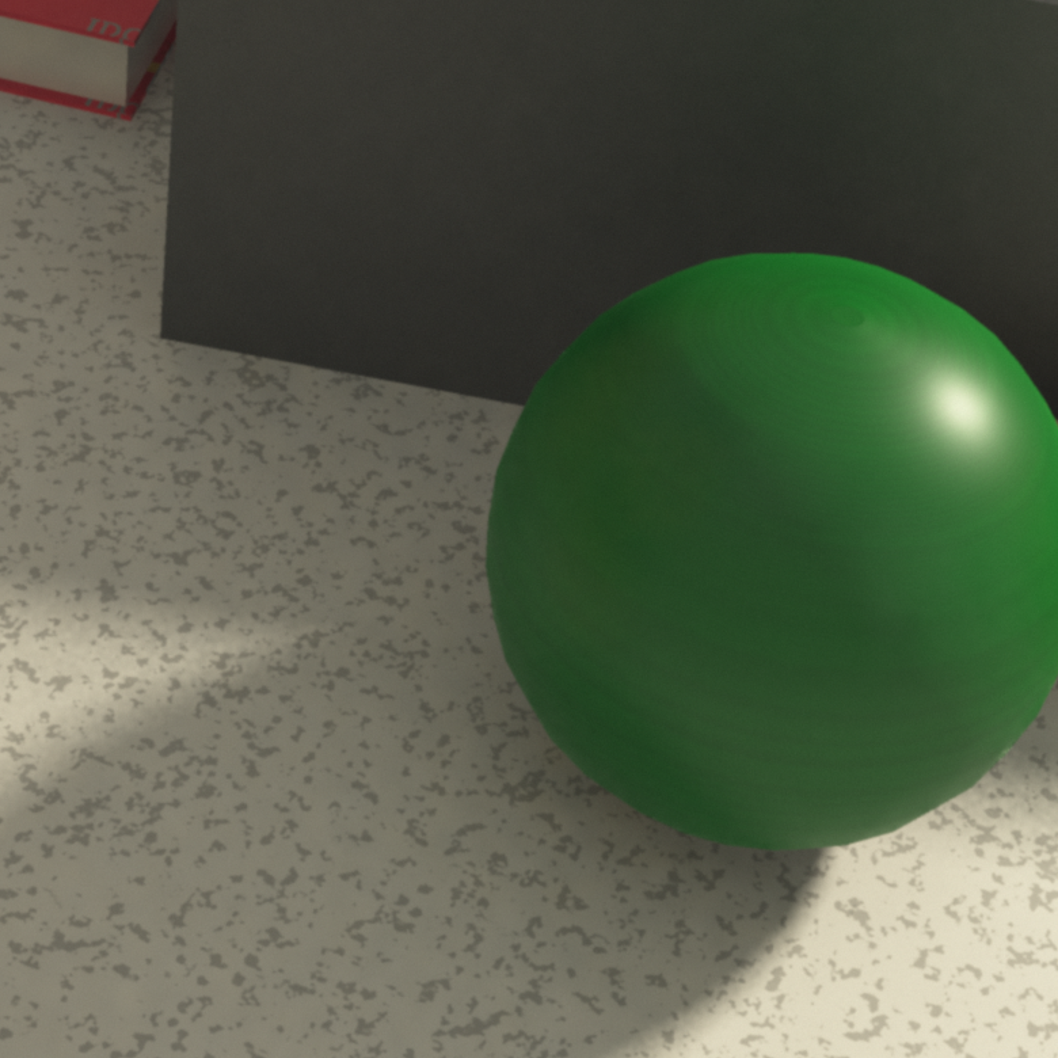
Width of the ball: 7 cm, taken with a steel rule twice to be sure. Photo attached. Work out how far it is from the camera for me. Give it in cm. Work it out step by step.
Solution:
Real size = 7.0 cm (given)
Edges: (525, 694), (1046, 405)
Apparent size = √((1046 − 525)² + (694 − 405)²) = 596 px
Focal length ≈ 2630 px
Depth = focal length × real size ÷ apparent size = 2630 × 7.0 ÷ 596 = 30.9 cm
